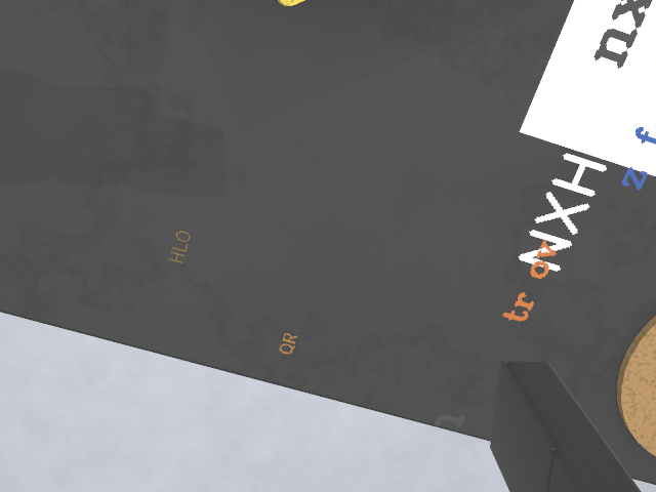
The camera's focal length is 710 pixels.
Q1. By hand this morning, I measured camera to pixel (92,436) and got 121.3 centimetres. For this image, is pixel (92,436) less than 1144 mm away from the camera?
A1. No

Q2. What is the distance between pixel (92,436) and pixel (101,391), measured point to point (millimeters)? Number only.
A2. 91

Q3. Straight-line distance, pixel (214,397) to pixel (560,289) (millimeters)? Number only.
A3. 960

